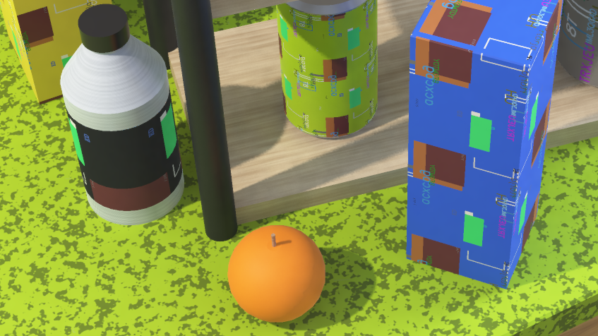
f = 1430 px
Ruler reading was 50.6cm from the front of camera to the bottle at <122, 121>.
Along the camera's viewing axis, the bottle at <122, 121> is 50.6cm out.
